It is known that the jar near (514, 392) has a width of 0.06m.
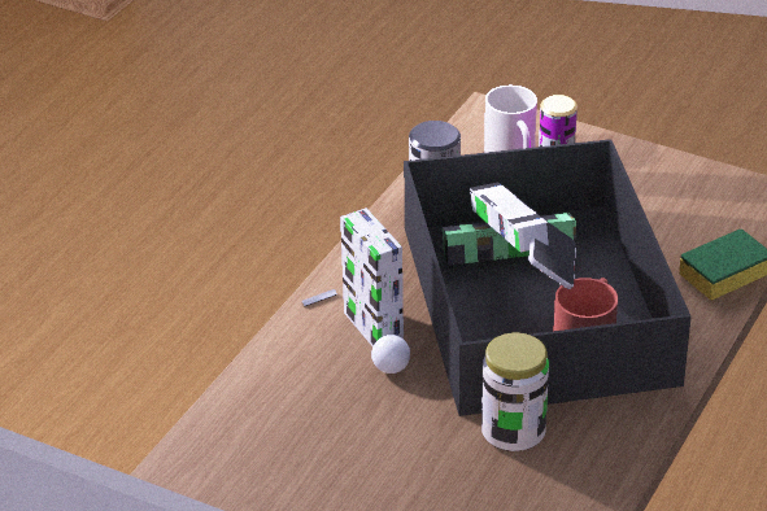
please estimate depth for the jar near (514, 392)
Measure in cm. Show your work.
Real span = 6.0 cm (as stated)
Endpoints: (483, 391), (547, 393)
Span in the image = sqrt((547 - 483)^2 + (393 - 391)^2) = 64 px
Focal length ≈ 1960 px
Depth = focal length * real span / span in the image = 1960 * 6.0 / 64 = 183.8 cm
